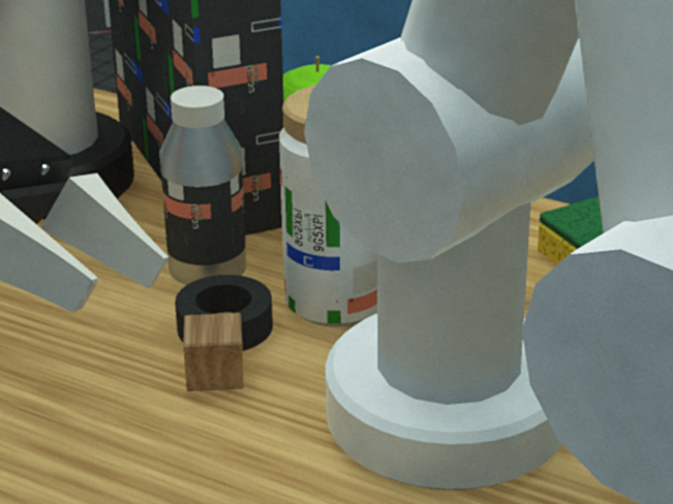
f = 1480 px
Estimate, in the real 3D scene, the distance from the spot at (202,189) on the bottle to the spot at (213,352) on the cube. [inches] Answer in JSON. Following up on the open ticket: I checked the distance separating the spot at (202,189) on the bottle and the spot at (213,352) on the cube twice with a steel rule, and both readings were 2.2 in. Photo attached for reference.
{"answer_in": 2.2}
